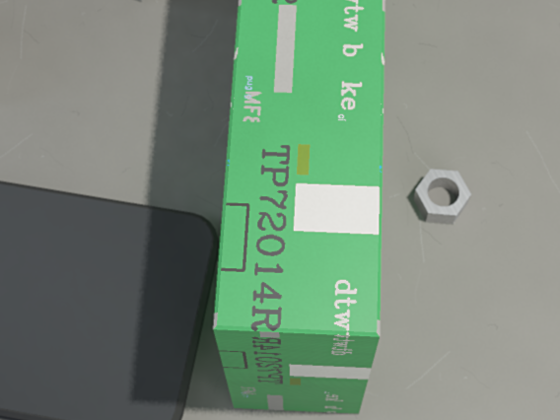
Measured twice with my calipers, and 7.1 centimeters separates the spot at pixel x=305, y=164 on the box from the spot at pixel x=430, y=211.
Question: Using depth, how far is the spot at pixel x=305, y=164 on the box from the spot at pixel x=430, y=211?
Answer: 7.1 centimeters

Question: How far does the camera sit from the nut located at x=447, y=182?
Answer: approximately 26.8 centimeters

